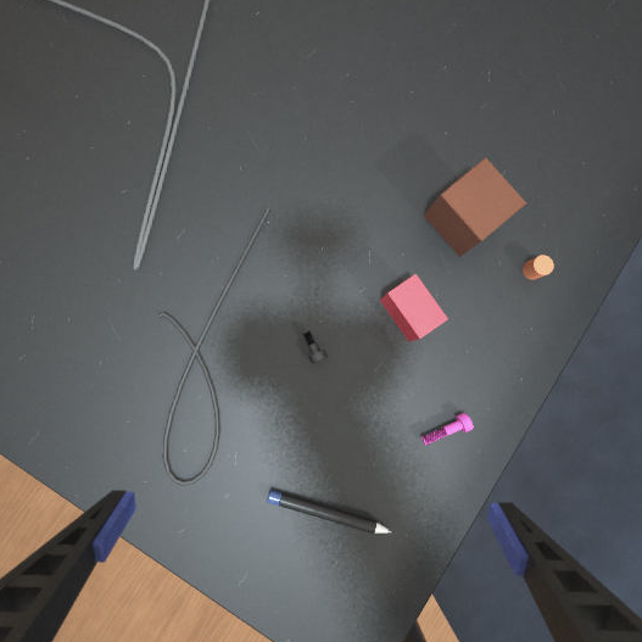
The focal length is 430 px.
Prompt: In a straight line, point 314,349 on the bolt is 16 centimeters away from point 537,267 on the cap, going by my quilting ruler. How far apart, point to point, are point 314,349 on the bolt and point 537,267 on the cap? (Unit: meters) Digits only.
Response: 0.16

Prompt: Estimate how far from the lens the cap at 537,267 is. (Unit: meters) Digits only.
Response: 0.289

